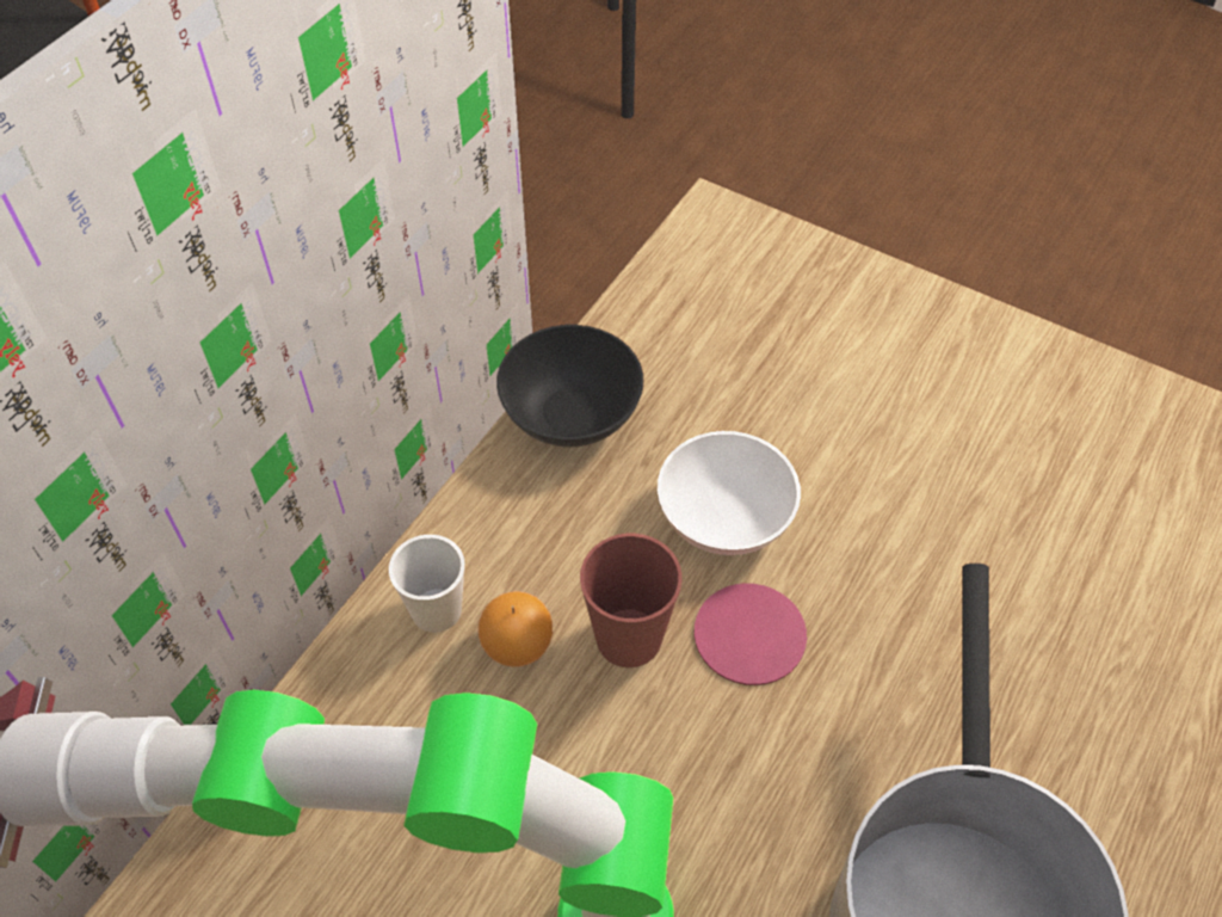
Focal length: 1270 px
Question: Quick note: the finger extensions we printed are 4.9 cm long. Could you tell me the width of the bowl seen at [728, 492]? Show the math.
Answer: Distance from the camera ≈ 121.9 cm
Endpoints: (681, 444), (775, 539)
Size in the image = √((775 − 681)² + (539 − 444)²) = 134 px
True size = distance from the camera × size in the image / focal length = 121.9 × 134 / 1270 = 12.9 cm
